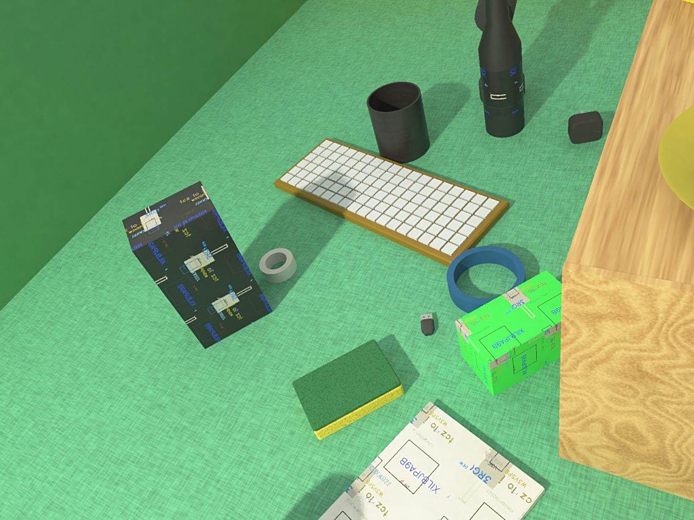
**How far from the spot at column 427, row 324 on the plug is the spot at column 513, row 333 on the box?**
5 in

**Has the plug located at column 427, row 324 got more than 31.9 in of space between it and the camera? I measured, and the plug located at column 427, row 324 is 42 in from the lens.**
yes

